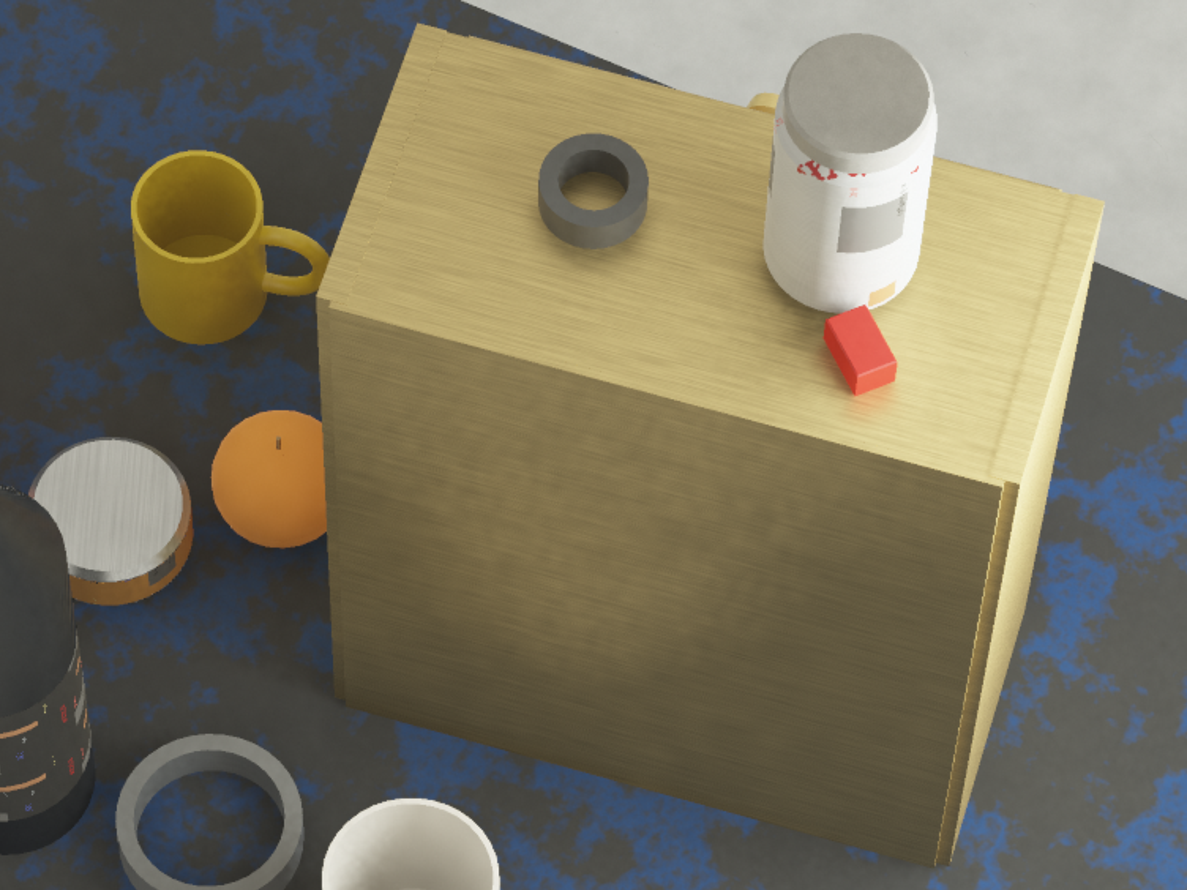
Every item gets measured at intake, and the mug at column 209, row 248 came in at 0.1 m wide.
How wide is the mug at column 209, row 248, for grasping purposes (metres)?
0.1 m

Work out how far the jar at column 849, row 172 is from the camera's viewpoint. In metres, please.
2.49 m

